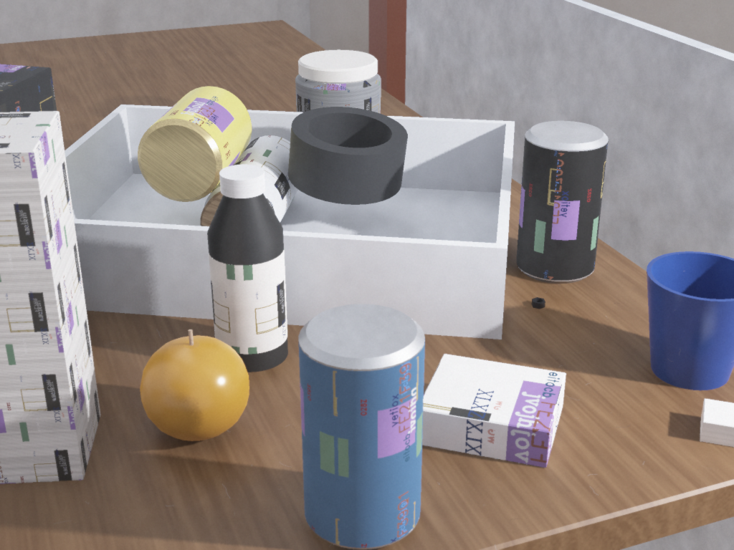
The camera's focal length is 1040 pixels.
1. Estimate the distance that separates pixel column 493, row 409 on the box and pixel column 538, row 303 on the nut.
0.194 metres
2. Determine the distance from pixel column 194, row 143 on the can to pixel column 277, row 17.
4.148 metres
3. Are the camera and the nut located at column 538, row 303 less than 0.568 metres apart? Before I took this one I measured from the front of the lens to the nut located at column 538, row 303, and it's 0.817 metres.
no
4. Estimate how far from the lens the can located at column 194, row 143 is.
0.861 metres
